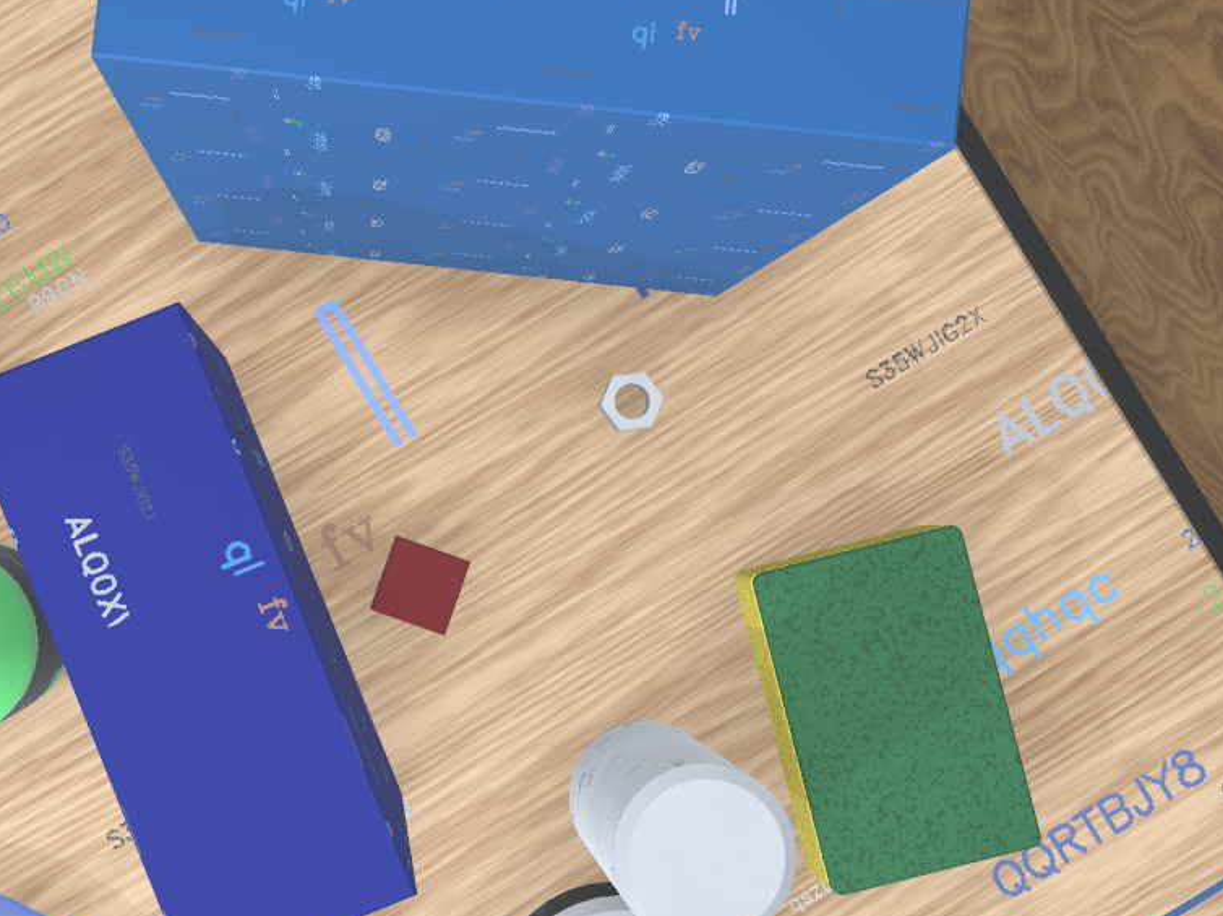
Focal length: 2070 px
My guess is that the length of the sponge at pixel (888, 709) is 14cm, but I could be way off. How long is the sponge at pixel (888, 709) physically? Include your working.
Distance from the camera ≈ 69.0 cm
Edge pixels: (846, 545), (930, 873)
Apparent span = sqrt((930 - 846)^2 + (873 - 545)^2) = 339 px
Physical span = distance from the camera * apparent span / focal length = 69.0 * 339 / 2070 = 11.3 cm
